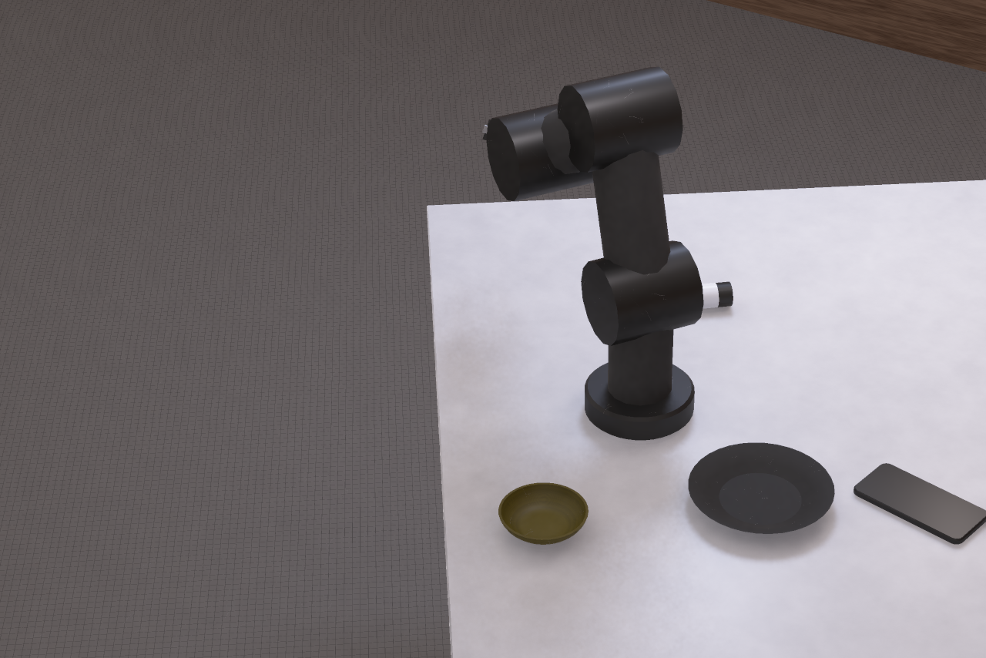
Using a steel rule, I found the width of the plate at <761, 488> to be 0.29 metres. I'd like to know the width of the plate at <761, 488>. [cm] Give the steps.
Physical span ≈ 29.0 cm (given)
Answer: 29.0 cm
